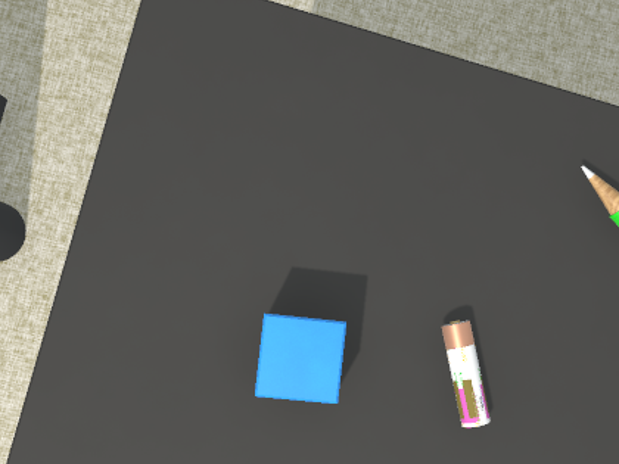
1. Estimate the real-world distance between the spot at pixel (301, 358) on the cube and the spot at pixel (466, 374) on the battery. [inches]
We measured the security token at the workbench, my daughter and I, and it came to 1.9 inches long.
That's roughly 4.2 inches.
